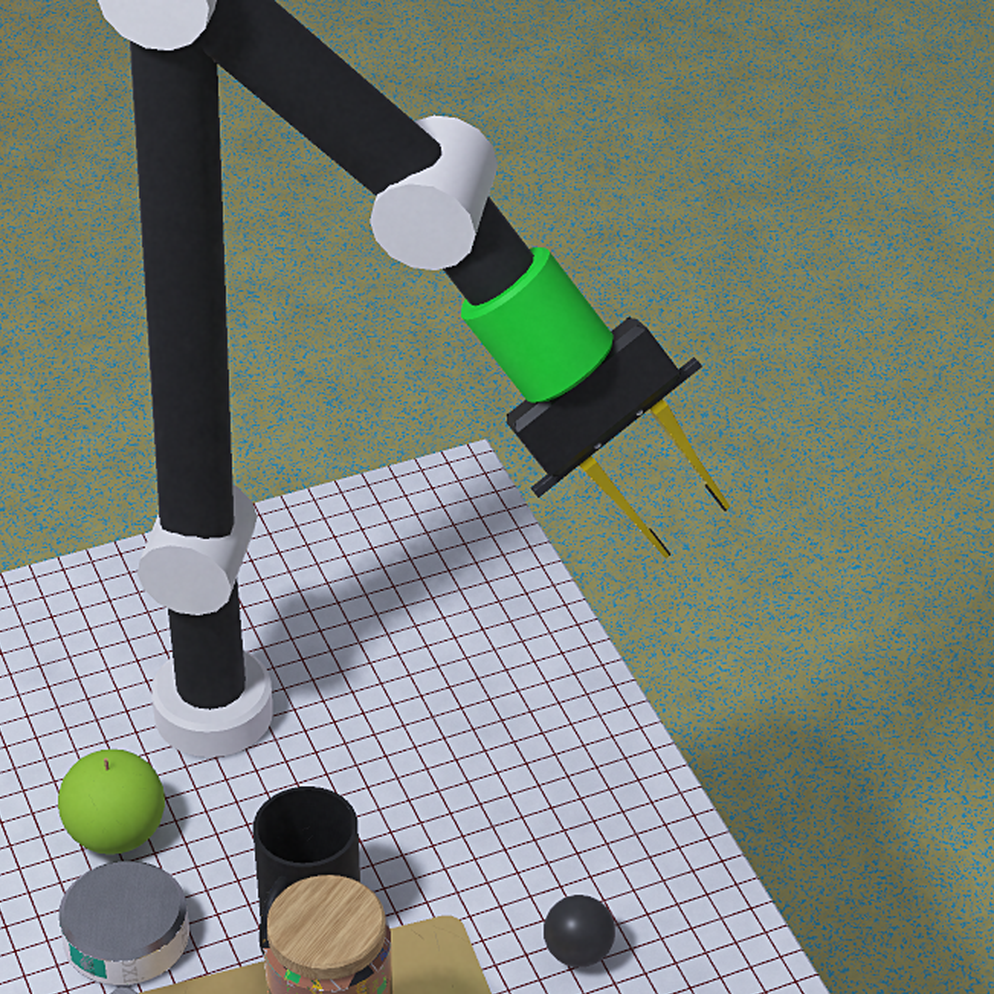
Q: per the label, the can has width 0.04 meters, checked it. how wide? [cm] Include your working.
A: Actual size ≈ 4.0 cm (your figure)
So the width is 4.0 cm.
